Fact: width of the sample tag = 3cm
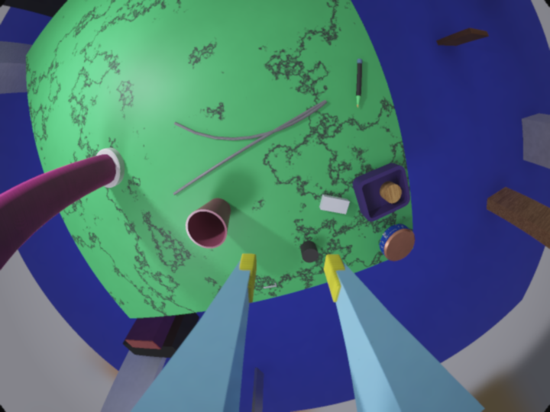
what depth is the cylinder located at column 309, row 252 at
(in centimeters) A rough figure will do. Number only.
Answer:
41
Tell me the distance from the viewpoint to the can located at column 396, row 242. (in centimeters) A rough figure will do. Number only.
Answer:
40
